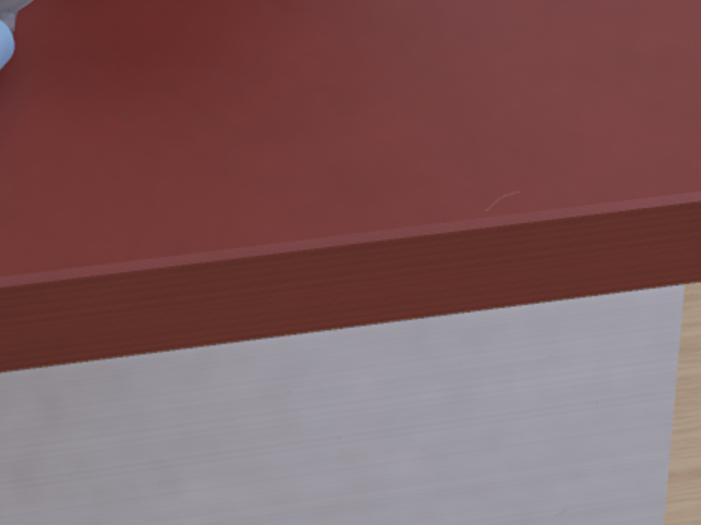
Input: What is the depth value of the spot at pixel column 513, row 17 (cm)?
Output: 92.9 centimeters.
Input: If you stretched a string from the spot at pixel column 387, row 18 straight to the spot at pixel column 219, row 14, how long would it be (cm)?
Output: 5.2 centimeters.
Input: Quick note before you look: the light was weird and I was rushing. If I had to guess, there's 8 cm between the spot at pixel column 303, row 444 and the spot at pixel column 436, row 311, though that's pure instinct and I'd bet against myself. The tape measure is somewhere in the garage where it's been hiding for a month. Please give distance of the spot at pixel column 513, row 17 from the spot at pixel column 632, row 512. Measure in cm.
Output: 120.7 centimeters.
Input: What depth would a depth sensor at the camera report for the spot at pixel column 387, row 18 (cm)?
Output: 92.7 centimeters.
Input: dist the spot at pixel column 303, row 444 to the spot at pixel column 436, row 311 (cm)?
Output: 117.2 centimeters.
